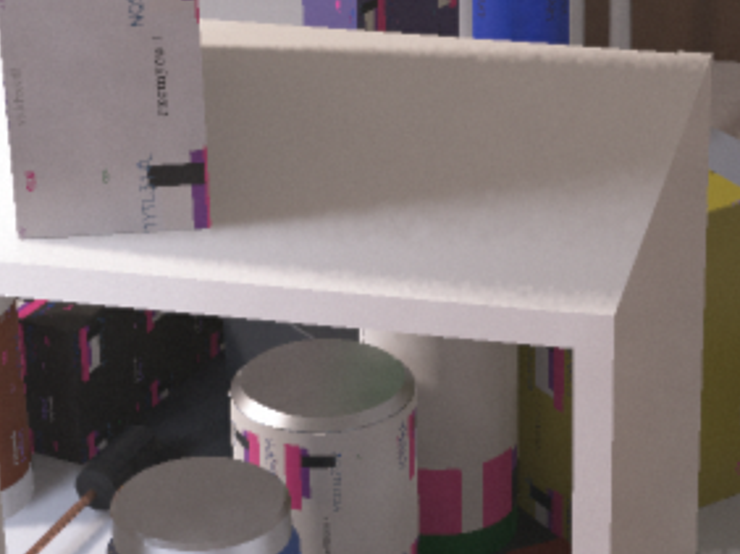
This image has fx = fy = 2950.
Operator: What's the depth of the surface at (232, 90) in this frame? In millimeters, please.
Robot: approximately 966 millimeters
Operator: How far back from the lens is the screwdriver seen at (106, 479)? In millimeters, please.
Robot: approximately 1291 millimeters
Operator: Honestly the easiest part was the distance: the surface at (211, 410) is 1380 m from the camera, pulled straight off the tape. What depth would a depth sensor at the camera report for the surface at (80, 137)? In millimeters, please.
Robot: approximately 855 millimeters
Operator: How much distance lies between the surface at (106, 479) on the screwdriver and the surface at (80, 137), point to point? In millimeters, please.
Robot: approximately 455 millimeters
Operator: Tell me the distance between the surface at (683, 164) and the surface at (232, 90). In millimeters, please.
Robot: approximately 150 millimeters
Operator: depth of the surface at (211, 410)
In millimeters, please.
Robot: Roughly 1380 millimeters. The 1380 m figure must have the wrong number or unit.
